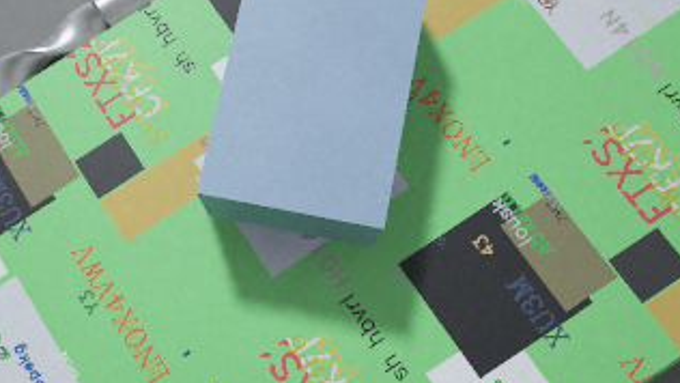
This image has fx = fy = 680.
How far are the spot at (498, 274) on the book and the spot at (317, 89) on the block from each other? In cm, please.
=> About 6 centimeters.
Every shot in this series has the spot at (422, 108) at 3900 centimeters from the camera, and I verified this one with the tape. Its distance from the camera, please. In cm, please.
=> About 17.4 centimeters, going by the photo. Is 3900 centimeters a typo?
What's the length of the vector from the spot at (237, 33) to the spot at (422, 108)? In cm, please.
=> About 5 centimeters.
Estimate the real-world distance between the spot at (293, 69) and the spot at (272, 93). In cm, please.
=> About 0.7 centimeters.
